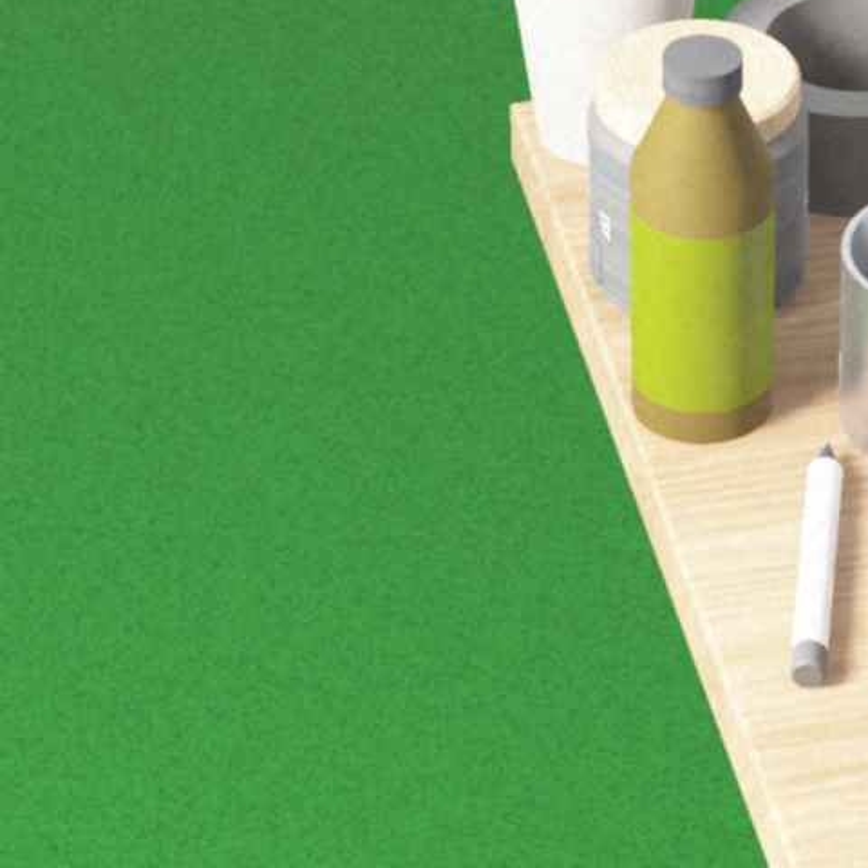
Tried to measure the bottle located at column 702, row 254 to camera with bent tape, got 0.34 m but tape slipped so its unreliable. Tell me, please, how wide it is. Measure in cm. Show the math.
Depth ≈ 217.4 cm
Opposite edges: (630, 239), (773, 239)
Size in the image = 773 − 630 = 143 px
Focal length ≈ 5860 px
Real size = depth × size in the image ÷ focal length = 217.4 × 143 ÷ 5860 = 5.3 cm
